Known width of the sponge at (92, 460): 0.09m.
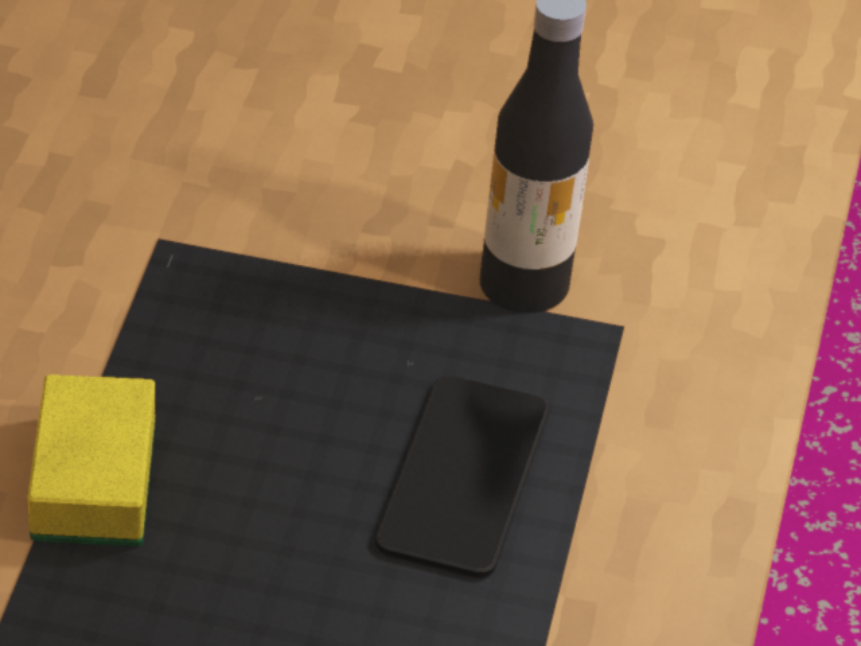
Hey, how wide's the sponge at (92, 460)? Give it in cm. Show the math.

True size ≈ 9.0 cm (from the question)
No estimate is needed, so the answer is 9.0 cm.
